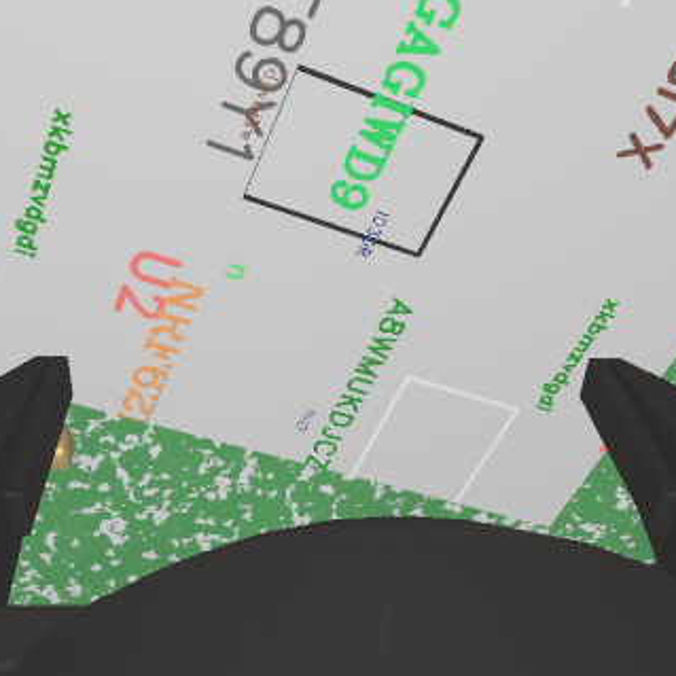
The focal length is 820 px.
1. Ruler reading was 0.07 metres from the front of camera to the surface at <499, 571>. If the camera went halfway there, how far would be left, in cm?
It works out to 3.5 centimetres.
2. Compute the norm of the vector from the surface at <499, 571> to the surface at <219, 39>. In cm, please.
It comes to 22.9 centimetres.
